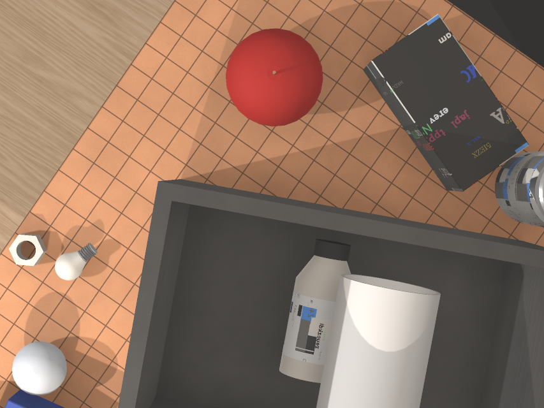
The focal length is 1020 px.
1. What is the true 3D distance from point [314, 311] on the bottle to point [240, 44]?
224 mm
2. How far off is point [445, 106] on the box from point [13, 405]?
426 mm
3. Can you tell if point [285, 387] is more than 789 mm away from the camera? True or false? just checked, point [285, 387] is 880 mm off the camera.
True
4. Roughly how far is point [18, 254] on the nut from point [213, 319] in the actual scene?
175 mm
